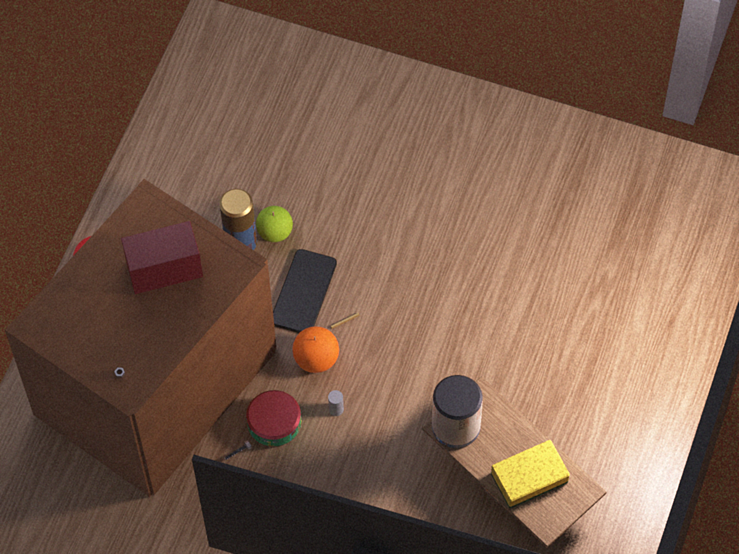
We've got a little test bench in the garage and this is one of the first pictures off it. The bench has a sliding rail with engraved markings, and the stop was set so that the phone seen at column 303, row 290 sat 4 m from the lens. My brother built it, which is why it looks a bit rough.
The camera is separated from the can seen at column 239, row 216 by 3.92 m.
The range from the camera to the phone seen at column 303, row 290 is 4 m.
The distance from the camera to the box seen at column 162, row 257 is 3.58 m.
